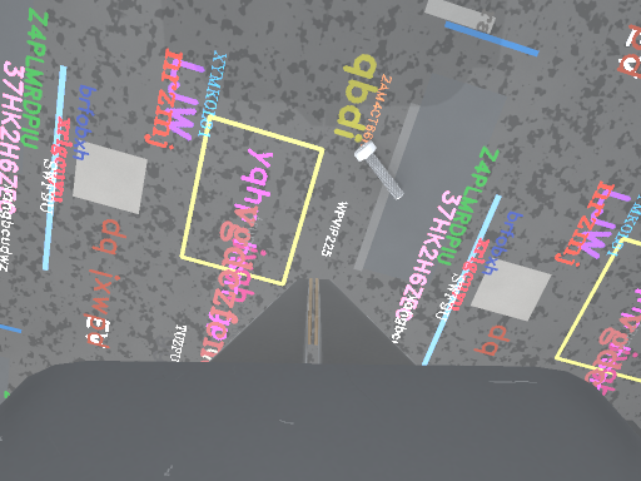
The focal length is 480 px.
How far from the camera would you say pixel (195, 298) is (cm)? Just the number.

28.7

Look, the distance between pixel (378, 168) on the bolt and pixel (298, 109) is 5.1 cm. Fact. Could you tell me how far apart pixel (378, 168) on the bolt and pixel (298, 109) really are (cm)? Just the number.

5.1

